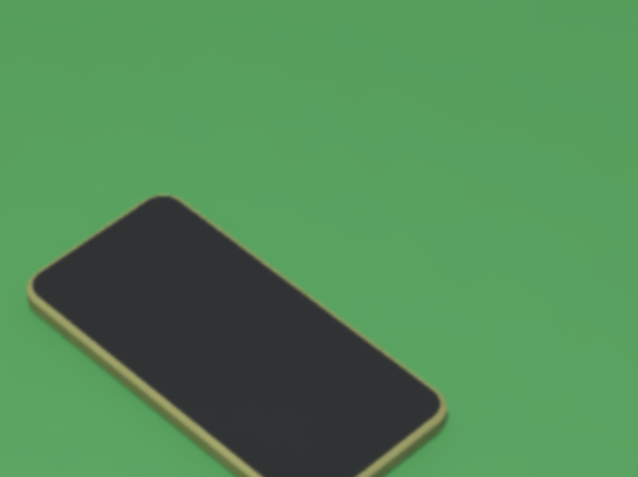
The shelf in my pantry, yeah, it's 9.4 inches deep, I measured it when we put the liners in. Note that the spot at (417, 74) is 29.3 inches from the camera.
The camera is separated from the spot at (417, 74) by 29.3 inches.
